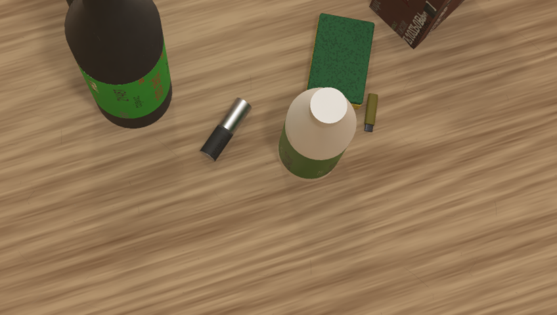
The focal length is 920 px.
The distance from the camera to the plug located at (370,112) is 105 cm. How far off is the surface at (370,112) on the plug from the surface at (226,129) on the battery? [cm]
17

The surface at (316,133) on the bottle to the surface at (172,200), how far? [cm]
22

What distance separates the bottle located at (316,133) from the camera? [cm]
88

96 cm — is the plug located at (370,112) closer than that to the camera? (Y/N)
N.

